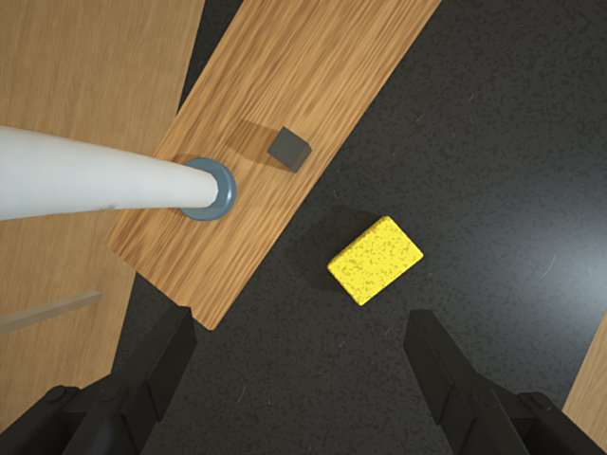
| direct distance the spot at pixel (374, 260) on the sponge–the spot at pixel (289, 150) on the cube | 17 centimeters |
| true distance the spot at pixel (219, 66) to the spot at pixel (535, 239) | 47.4 centimeters |
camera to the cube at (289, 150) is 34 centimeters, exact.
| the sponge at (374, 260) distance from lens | 32.8 centimeters |
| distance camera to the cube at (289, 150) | 34 centimeters |
